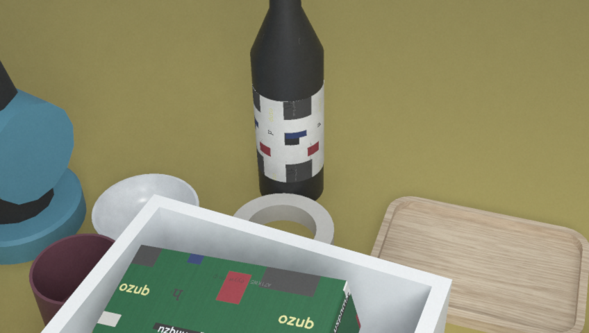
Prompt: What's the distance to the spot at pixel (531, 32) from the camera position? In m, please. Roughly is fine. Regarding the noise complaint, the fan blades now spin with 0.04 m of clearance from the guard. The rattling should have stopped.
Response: I'd estimate 1.19 m.

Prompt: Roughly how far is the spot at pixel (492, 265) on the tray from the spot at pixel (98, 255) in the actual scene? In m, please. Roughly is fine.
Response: Roughly 0.4 m.

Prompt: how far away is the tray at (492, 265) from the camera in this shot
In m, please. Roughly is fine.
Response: The camera is 0.84 m from the tray at (492, 265).

